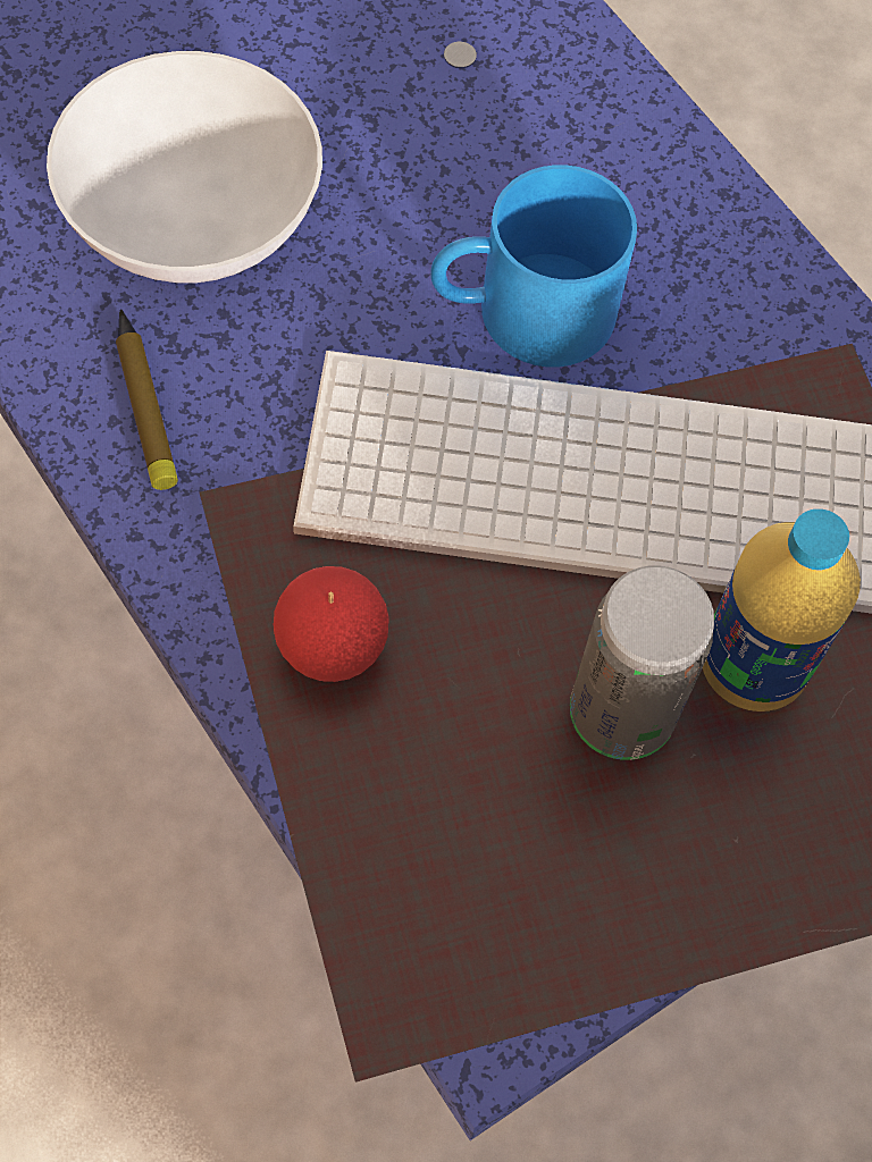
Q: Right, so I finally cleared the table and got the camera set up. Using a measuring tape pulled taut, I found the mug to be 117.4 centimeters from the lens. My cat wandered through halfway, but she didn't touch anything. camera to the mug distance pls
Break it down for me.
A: Depth = 117.4 cm (given)
So the depth is 117.4 cm.
